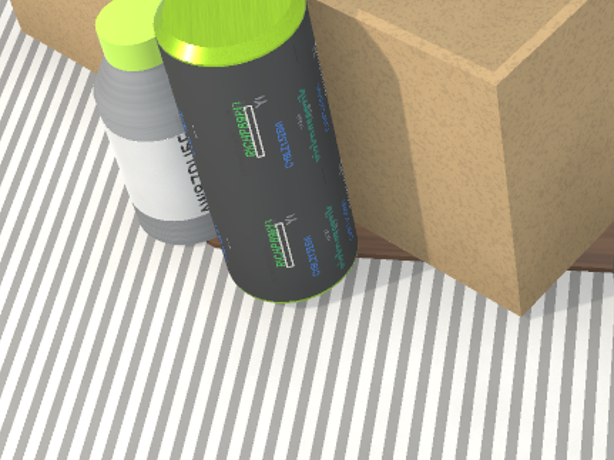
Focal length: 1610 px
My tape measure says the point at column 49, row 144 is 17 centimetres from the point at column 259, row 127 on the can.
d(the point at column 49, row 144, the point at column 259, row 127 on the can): 17 centimetres
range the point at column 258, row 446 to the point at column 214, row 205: 8 centimetres
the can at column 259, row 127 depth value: 49 centimetres
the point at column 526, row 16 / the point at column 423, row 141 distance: 15 centimetres
